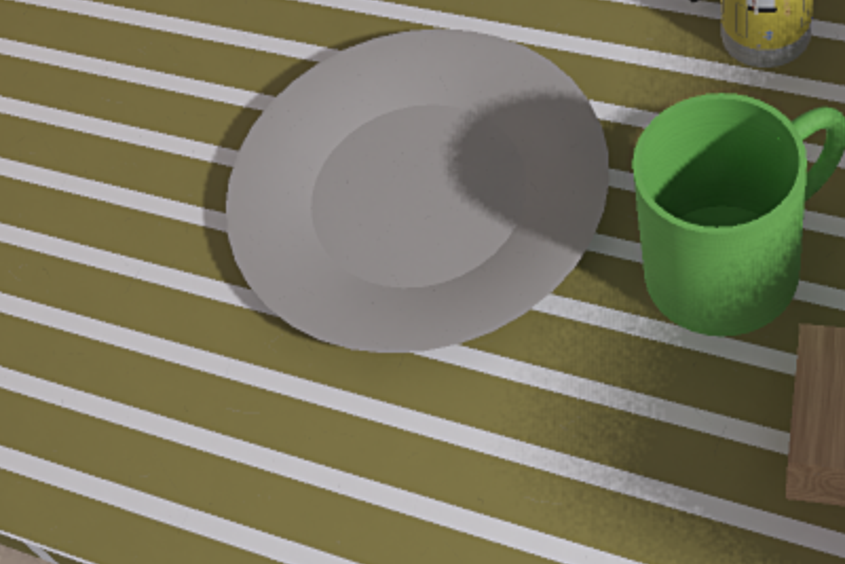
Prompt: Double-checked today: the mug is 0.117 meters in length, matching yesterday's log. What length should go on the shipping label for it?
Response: 0.117 meters

